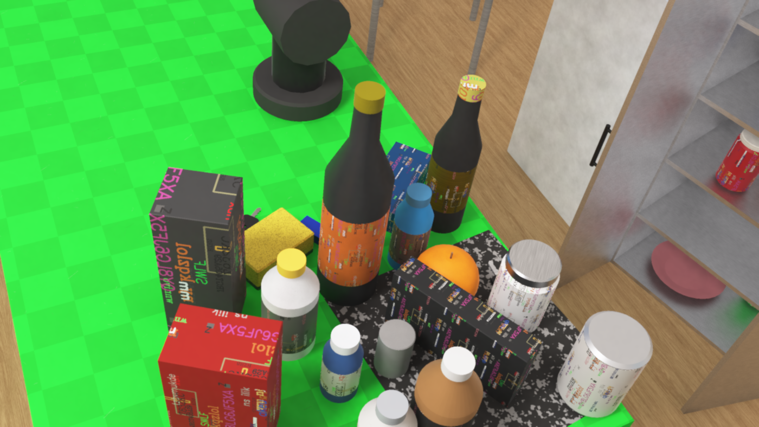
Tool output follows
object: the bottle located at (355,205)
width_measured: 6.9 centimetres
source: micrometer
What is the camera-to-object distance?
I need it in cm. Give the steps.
Physical span = 6.9 cm (given)
Endpoints: (323, 191), (391, 196)
Span in the image = sqrt((391 - 323)^2 + (196 - 191)^2) = 68 px
Focal length ≈ 760 px
Distance = focal length * physical span / span in the image = 760 * 6.9 / 68 = 77.1 cm
